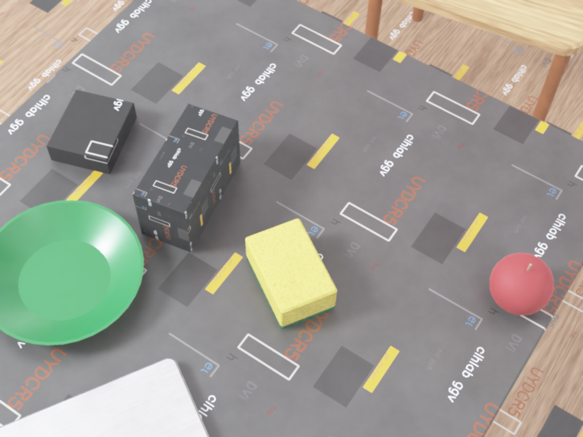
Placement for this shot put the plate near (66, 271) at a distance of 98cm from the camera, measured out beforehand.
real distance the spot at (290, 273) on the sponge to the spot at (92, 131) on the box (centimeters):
29.4
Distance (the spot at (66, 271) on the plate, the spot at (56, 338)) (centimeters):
8.7
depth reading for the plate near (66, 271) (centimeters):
98
